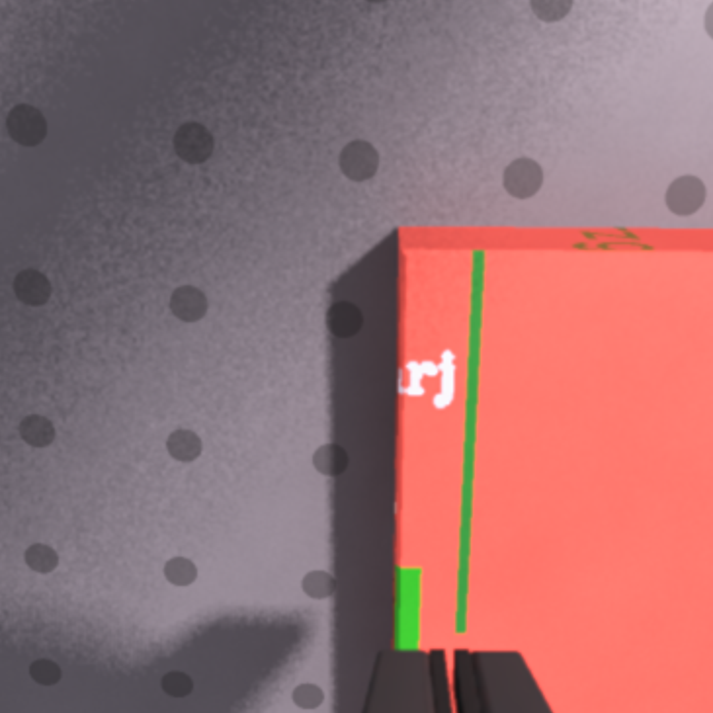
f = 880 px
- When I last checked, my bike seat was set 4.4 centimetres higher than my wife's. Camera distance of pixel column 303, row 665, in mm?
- 171 mm
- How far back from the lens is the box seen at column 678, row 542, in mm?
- 137 mm
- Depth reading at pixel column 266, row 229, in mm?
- 144 mm
